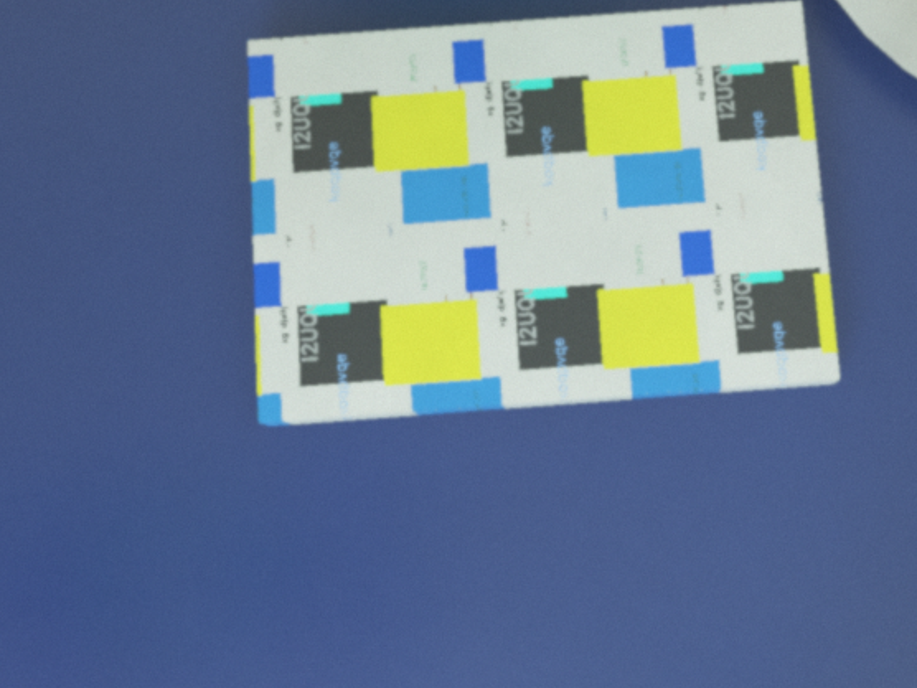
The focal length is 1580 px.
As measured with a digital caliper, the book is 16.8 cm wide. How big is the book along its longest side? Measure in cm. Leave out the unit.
24.4
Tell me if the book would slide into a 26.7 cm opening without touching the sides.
yes
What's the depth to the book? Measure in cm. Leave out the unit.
68.2
